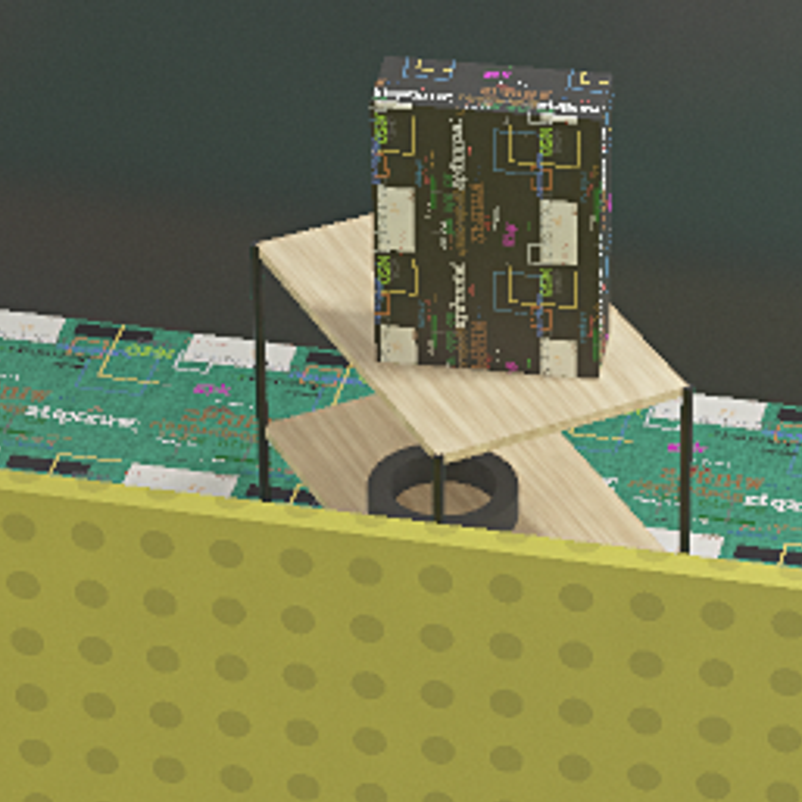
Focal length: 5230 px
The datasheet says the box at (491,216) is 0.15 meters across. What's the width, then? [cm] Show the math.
Real size = 15.0 cm (from the question)
Answer: 15.0 cm
